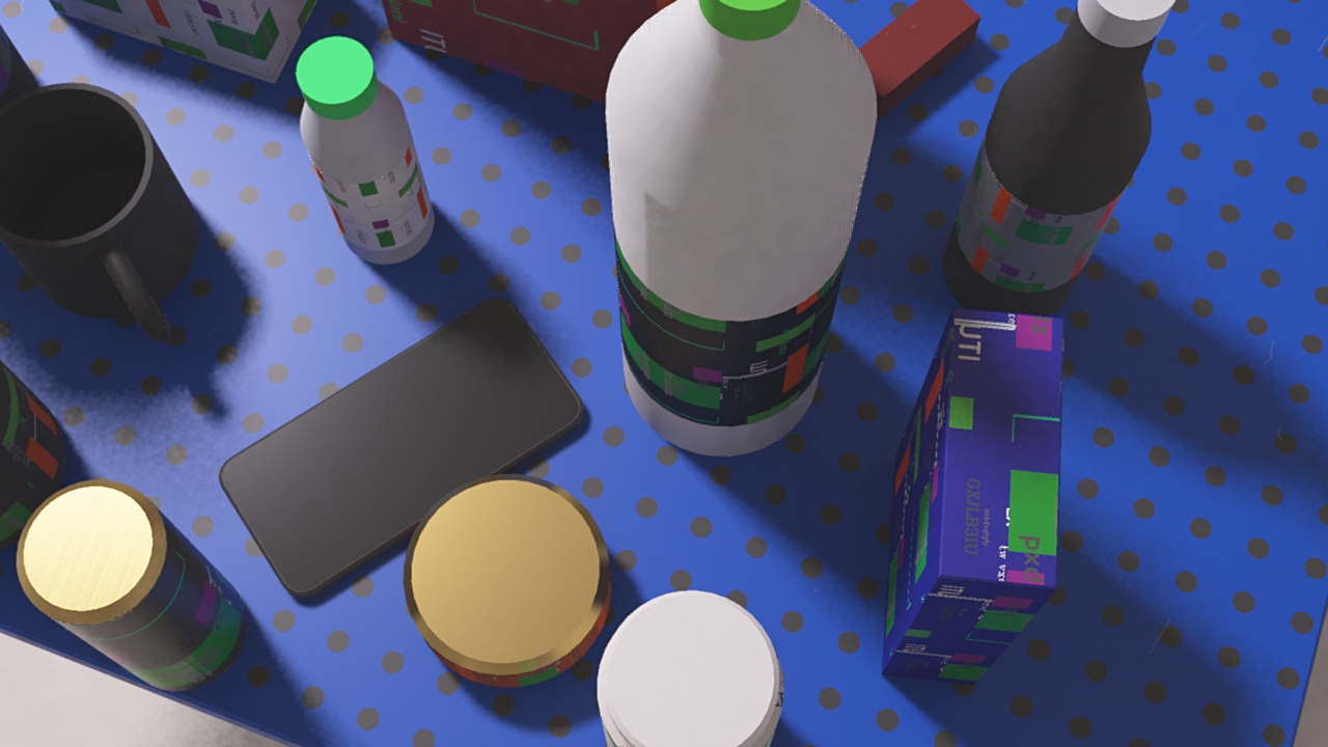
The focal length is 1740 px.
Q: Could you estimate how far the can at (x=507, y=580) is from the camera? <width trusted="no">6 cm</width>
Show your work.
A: True size ~ 8.4 cm
Opposite edges: (404, 581), (610, 581)
Size in the image = 610 - 404 = 206 px
Depth = focal length * true size / size in the image = 1740 * 8.4 / 206 = 71.0 cm
